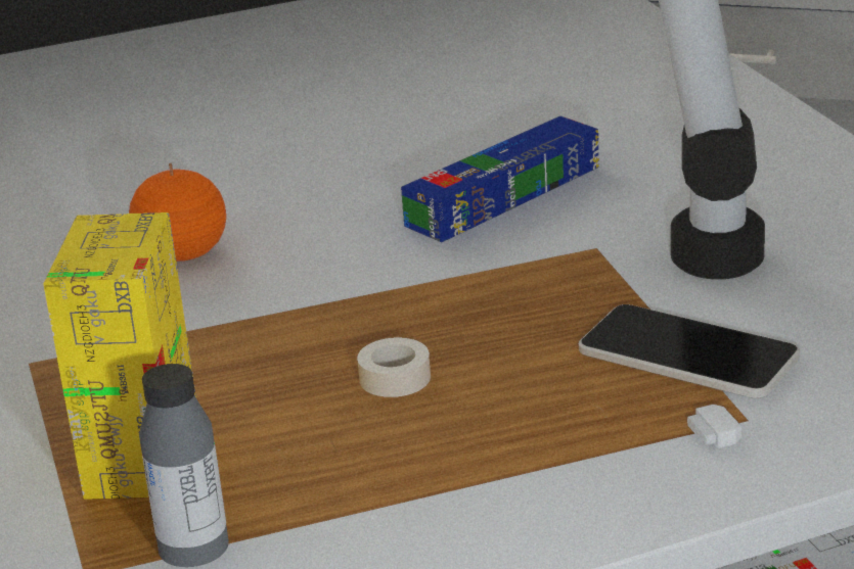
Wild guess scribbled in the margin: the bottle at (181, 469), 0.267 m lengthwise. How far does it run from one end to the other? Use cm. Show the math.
Distance ≈ 116.2 cm
Endpoints: (164, 364), (196, 565)
Span in the image = √((196 − 164)² + (565 − 364)²) = 204 px
Focal length ≈ 1910 px
True span = distance × span in the image / focal length = 116.2 × 204 / 1910 = 12.4 cm
